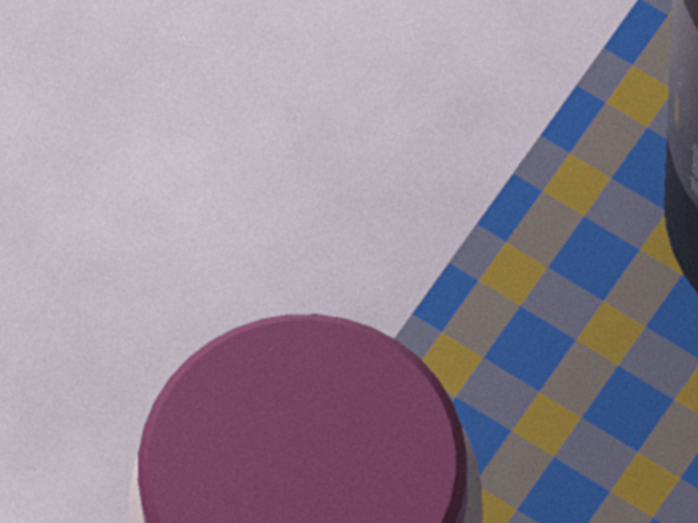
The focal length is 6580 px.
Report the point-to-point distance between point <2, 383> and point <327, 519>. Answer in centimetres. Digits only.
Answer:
15.8
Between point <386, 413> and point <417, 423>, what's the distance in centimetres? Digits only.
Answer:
0.6
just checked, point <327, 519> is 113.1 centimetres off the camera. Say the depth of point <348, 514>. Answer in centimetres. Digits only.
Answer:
113.1
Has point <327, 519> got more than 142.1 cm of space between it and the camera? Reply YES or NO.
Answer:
NO
